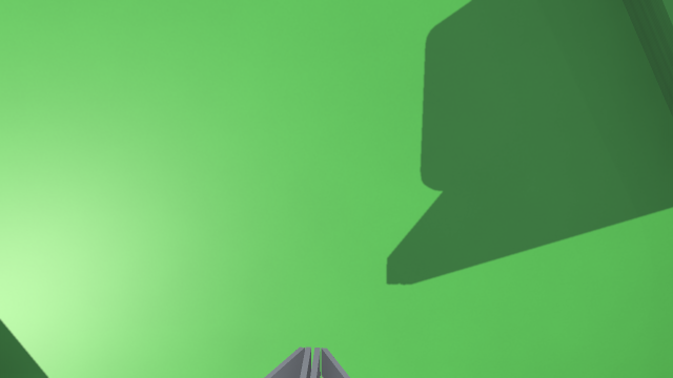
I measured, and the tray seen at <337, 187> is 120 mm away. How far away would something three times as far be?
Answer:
Going by the figure you gave, it's 360 mm.
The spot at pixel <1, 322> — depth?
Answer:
It's 132 mm away.
